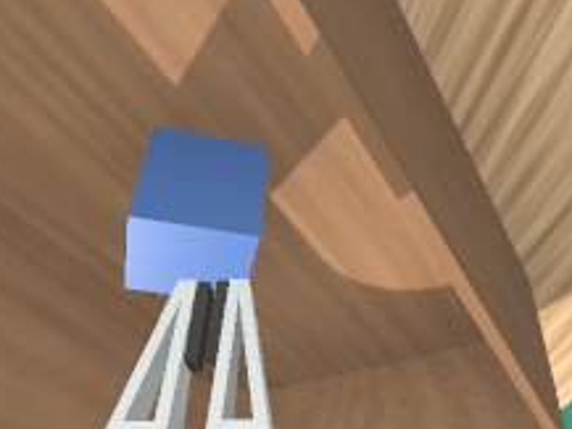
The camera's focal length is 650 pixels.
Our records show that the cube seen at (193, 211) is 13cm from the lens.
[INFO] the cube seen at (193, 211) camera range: 13cm
